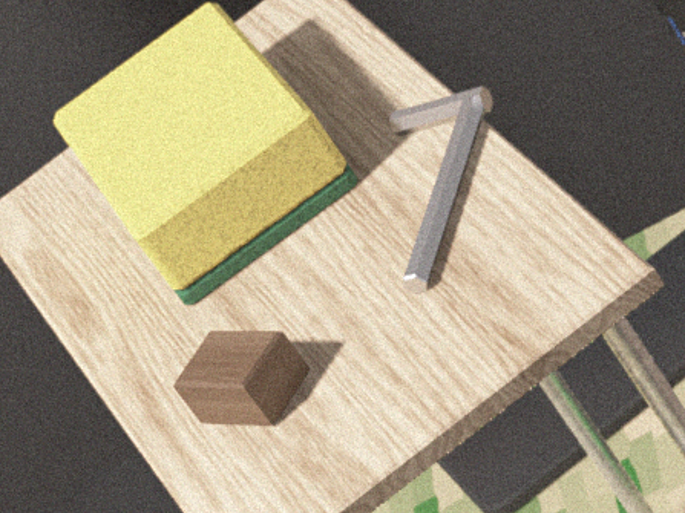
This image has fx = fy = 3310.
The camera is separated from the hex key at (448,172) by 95.7 centimeters.
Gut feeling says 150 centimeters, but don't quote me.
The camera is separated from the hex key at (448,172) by 95.7 centimeters.
